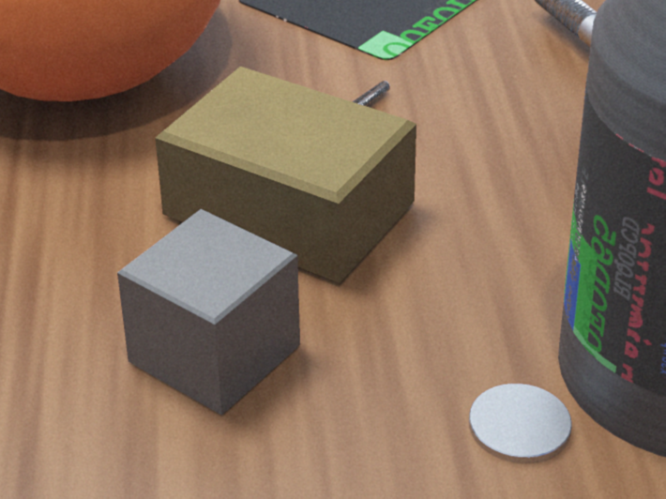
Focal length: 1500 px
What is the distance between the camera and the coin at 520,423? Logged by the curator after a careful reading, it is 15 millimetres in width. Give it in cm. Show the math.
Real span = 1.5 cm (your figure)
Edge pixels: (469, 423), (571, 423)
Apparent span = 571 - 469 = 102 px
Distance = focal length · real span / apparent span = 1500 · 1.5 / 102 = 22.1 cm
